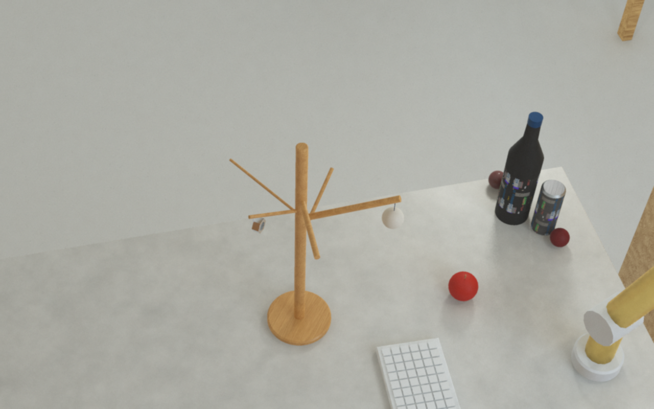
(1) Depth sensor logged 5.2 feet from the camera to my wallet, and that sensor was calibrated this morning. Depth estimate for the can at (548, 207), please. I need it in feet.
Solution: Approximately 7.3 feet.
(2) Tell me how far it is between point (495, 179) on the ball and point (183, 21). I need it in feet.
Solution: Somewhere around 5.7 feet.
